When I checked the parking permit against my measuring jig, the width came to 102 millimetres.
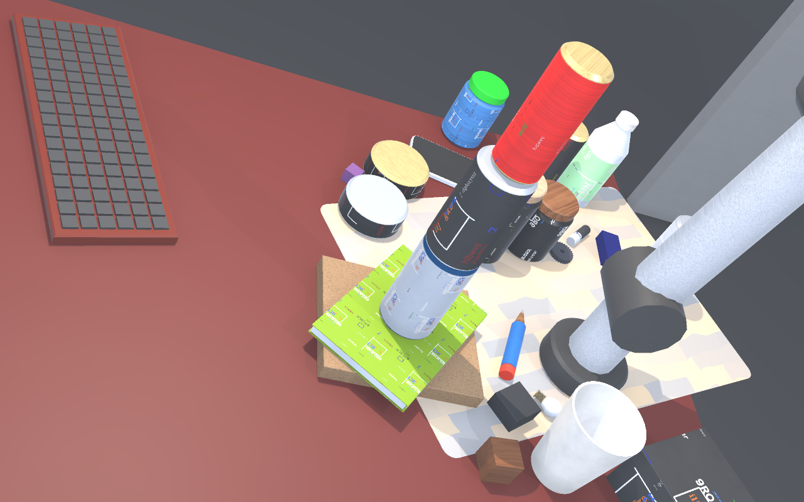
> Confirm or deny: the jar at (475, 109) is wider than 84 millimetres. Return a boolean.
False
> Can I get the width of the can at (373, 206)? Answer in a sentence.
I'd put it at 83 millimetres.
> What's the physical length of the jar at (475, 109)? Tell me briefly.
113 millimetres, roughly.
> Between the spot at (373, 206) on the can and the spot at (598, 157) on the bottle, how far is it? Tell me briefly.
About 375 millimetres apart.
